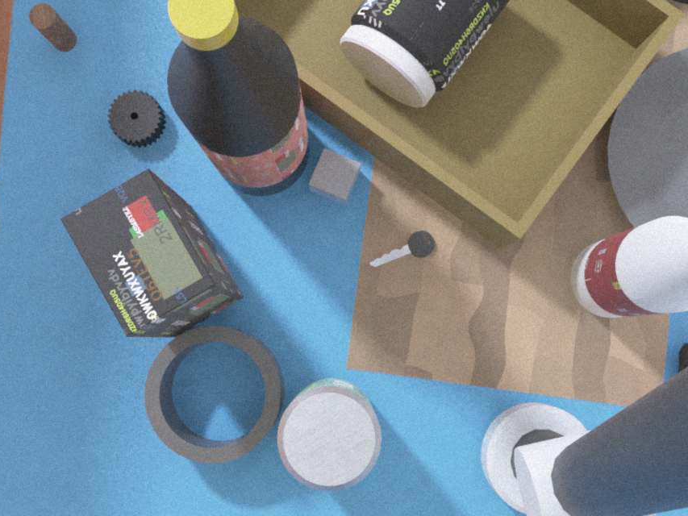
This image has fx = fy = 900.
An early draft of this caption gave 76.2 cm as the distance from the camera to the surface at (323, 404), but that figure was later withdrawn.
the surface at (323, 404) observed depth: 56.5 cm
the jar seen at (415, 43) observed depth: 62.2 cm
